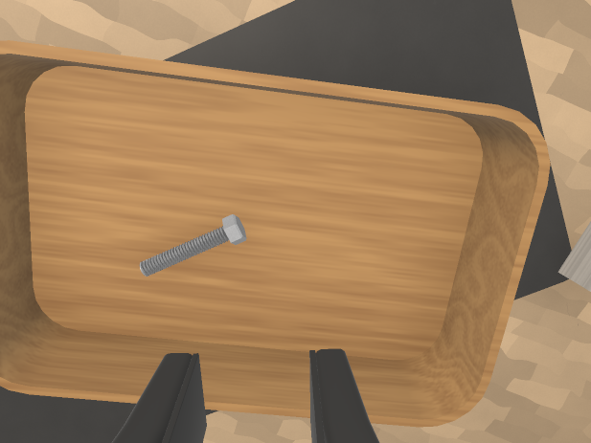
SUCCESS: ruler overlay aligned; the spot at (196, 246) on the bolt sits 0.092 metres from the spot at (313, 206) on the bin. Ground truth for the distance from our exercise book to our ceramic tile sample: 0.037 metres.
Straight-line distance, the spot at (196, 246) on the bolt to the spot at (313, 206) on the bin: 0.092 metres.
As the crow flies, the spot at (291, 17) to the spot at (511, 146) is 0.168 metres.
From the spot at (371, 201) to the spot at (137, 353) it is 0.213 metres.
